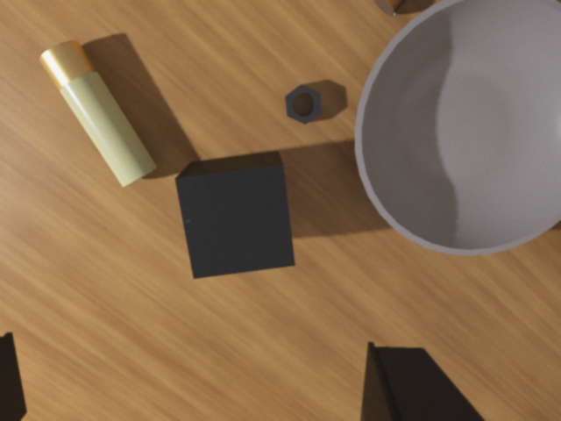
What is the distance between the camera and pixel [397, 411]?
61 millimeters.
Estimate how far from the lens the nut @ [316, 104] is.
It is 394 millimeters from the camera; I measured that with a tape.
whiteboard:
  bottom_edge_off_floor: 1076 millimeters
394 millimeters.
